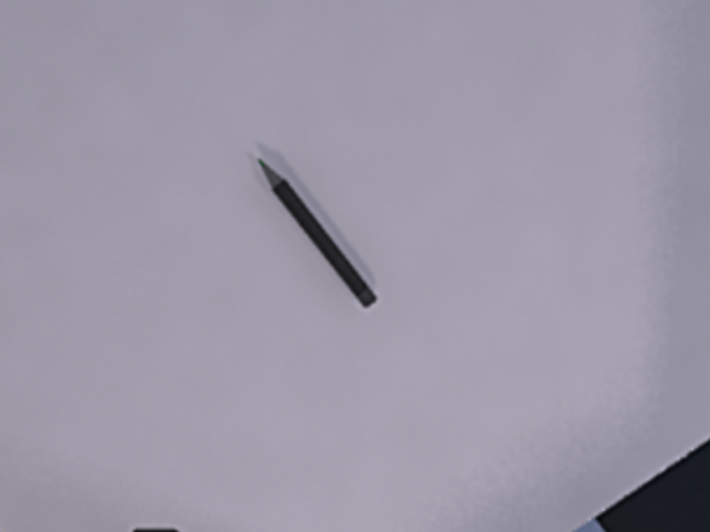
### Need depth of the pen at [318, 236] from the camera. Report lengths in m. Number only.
0.435

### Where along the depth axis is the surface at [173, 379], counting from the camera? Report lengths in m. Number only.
0.452

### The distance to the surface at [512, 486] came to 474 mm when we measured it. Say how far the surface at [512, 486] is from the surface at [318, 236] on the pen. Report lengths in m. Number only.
0.195

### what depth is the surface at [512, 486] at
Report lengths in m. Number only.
0.474

